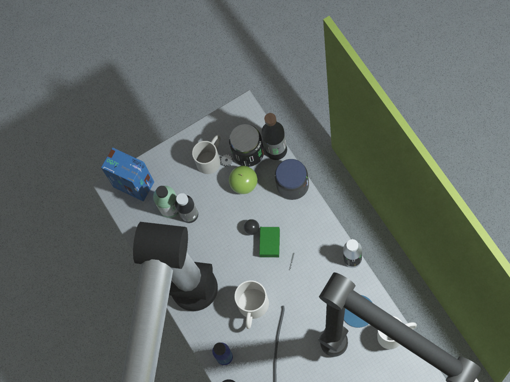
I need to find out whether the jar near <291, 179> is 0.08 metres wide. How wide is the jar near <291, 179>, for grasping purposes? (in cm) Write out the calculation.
Distance from the camera ≈ 303.0 cm
Opposite edges: (276, 182), (307, 176)
Apparent span = √((307 − 276)² + (182 − 176)²) = 32 px
Focal length ≈ 1150 px
True span = distance from the camera × apparent span / focal length = 303.0 × 32 / 1150 = 8.4 cm
